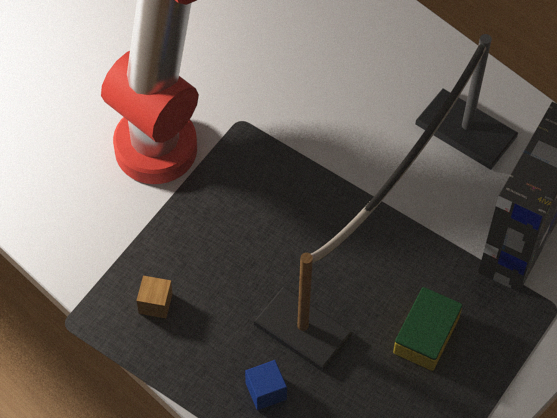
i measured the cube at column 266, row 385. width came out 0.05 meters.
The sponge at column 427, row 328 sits 2.07 meters from the camera.
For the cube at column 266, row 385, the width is 0.05 meters.
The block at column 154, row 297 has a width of 0.05 meters.
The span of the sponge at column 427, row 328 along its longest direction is 0.11 meters.
